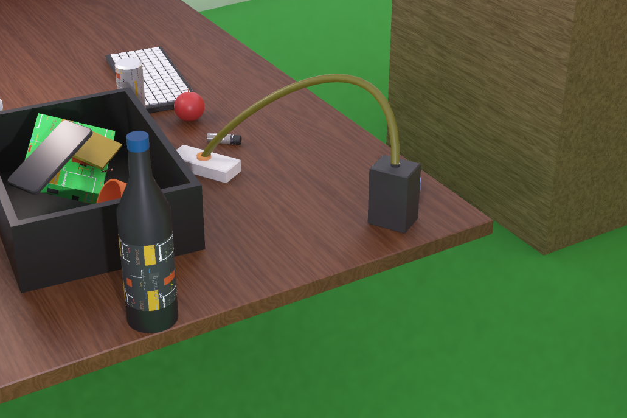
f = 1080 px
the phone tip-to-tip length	0.15 meters
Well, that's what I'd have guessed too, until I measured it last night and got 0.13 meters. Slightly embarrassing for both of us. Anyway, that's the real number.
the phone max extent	0.13 meters
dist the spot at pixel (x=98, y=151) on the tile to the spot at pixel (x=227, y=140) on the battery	0.26 meters
